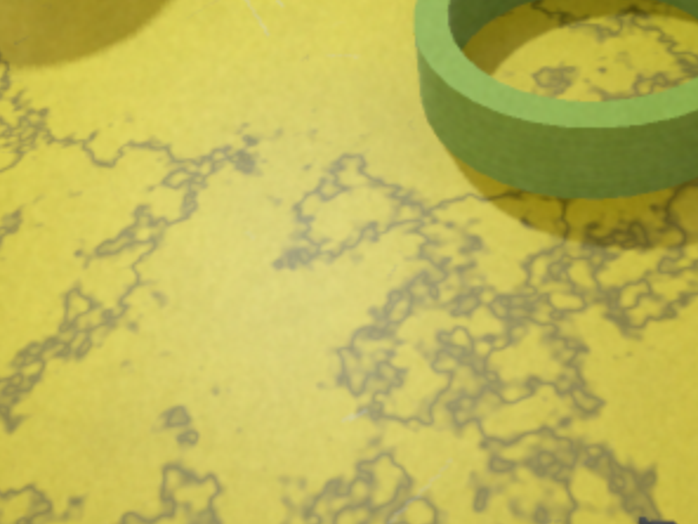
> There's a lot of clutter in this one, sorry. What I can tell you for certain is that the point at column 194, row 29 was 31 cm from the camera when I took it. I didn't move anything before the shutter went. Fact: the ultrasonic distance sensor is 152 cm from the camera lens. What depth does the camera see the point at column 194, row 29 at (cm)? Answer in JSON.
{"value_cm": 31}
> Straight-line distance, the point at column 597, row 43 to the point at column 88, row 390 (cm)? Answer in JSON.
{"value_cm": 17}
